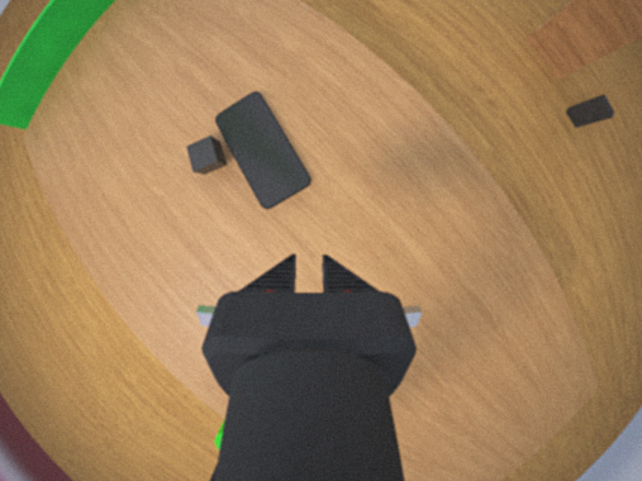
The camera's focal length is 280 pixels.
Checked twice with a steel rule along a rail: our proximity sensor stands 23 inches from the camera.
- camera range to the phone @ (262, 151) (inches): 12.3
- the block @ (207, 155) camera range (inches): 11.3
